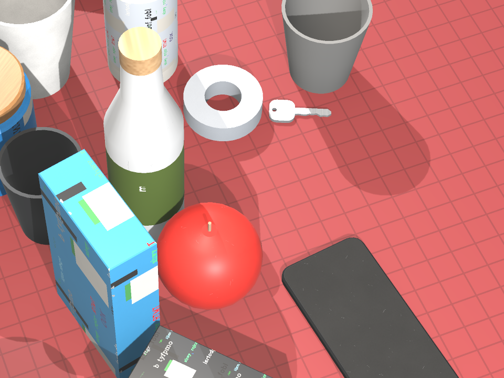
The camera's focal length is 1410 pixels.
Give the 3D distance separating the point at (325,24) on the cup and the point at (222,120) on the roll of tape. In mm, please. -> 133 mm
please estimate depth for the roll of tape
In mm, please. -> 1200 mm
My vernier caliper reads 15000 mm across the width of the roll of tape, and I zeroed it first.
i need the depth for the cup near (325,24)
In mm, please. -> 1242 mm
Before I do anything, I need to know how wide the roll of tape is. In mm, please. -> 15000 mm can't be right. It looks like about 68 mm.
